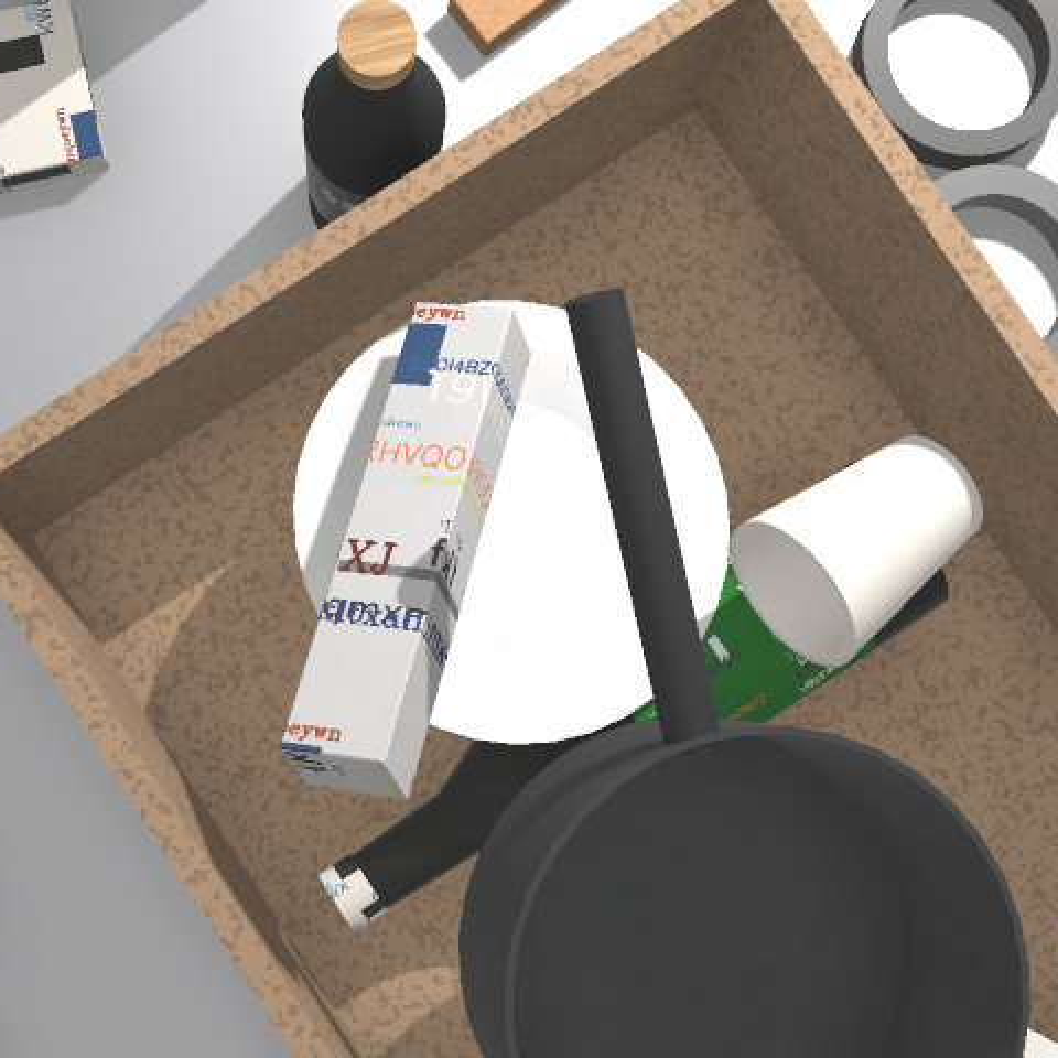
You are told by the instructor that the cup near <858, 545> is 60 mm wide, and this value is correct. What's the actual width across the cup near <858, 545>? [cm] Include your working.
Real span = 6.0 cm (as stated)
Answer: 6.0 cm
